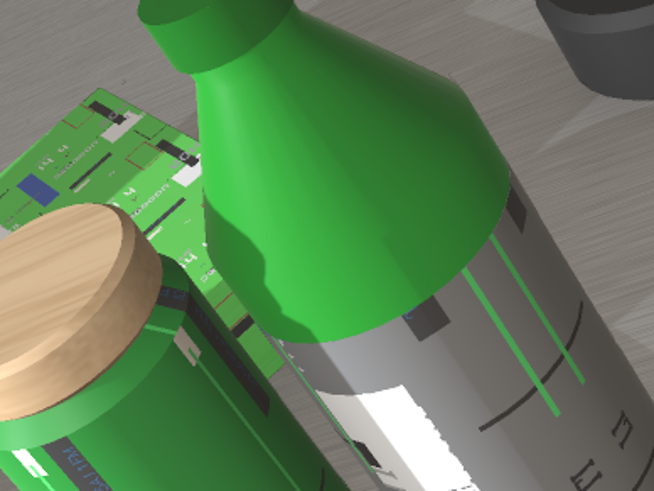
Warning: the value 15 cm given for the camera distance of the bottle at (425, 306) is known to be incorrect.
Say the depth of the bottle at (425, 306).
about 40.7 cm
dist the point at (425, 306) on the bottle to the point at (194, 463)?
about 6.1 cm
